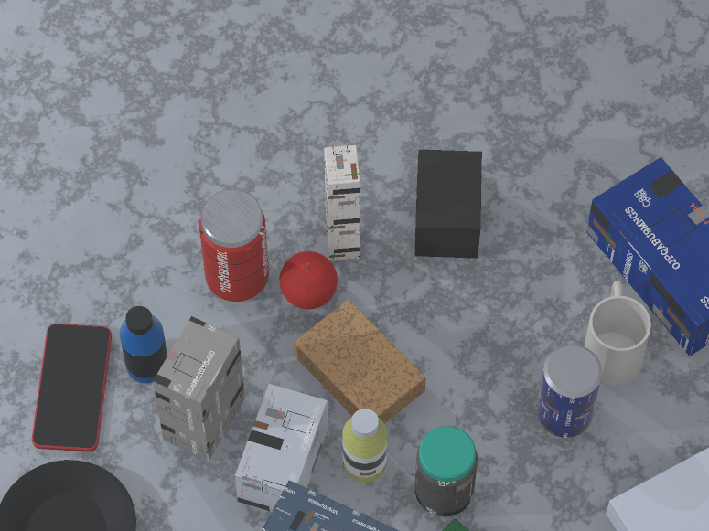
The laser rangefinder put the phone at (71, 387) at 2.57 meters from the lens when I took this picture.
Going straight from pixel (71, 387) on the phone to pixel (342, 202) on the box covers 0.35 meters.
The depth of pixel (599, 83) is 2.75 meters.
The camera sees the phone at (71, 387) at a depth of 2.57 meters.
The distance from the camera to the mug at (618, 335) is 2.6 meters.
